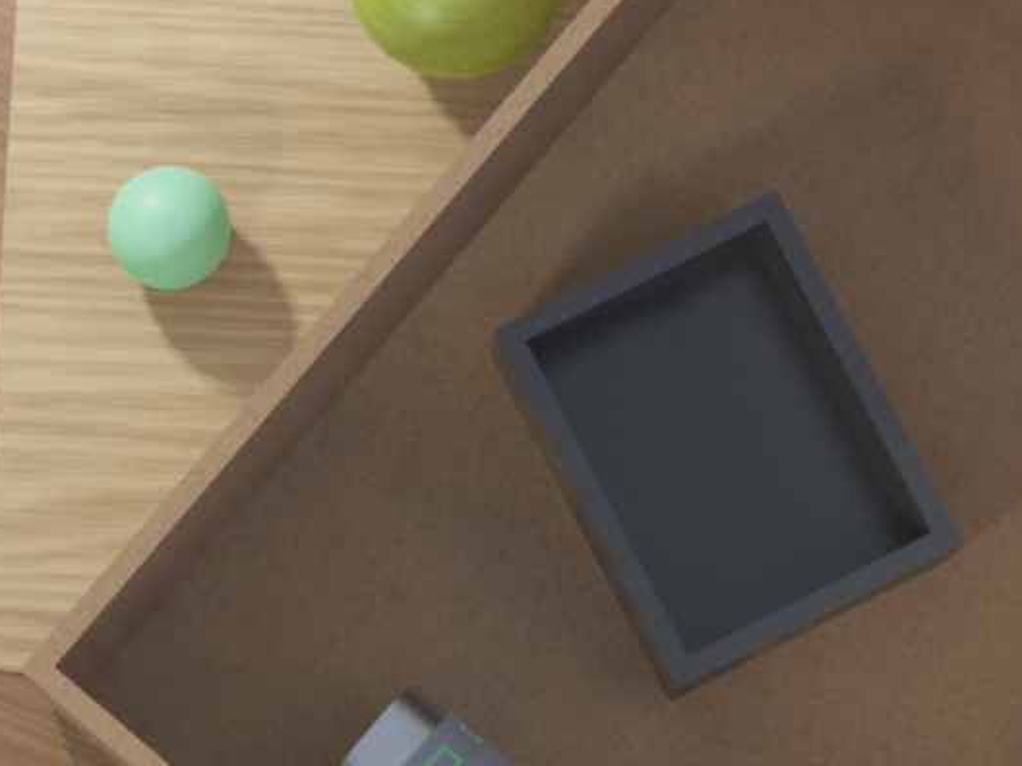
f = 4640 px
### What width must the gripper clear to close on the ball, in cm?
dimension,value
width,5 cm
5 cm

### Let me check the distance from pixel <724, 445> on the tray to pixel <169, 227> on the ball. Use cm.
I get 25 cm.

